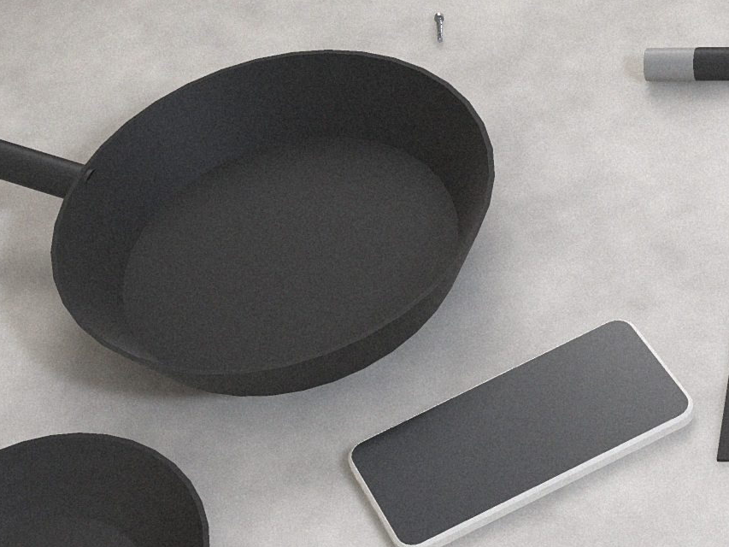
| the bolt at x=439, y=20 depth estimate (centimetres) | 125.2 |
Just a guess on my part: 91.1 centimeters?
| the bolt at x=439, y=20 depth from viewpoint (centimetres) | 125.2 |
